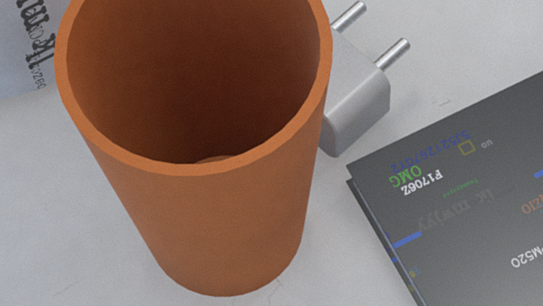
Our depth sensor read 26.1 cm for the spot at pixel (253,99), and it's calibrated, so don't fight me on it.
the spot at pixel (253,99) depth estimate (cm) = 26.1
